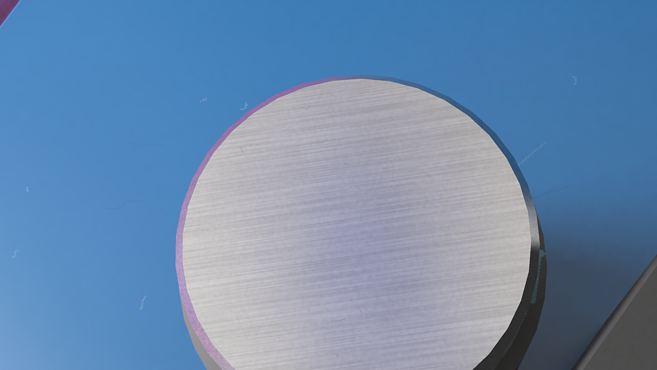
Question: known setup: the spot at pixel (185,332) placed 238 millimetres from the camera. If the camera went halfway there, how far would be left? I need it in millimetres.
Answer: 119 millimetres

